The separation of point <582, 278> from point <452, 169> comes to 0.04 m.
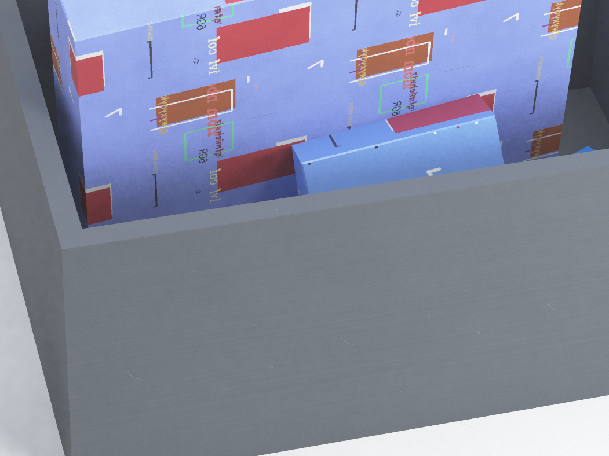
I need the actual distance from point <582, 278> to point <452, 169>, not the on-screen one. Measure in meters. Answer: I get 0.04 m.
